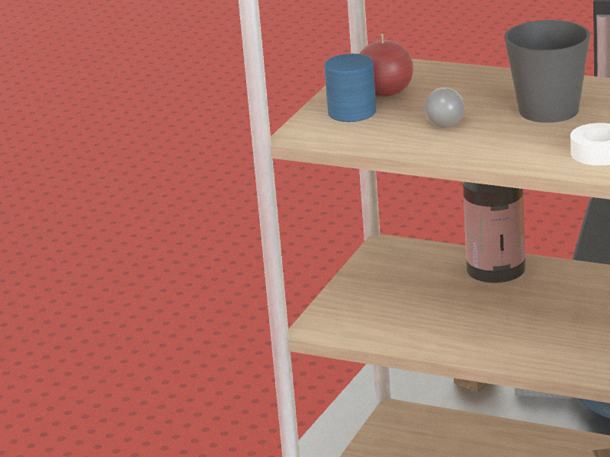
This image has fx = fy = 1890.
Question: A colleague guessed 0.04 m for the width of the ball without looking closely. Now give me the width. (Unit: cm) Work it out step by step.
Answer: Depth ≈ 185.4 cm
Edge pixels: (430, 94), (458, 121)
Size in pixels = sqrt((458 - 430)^2 + (121 - 94)^2) = 39 px
Physical size = depth * size in pixels / focal length = 185.4 * 39 / 1890 = 3.8 cm
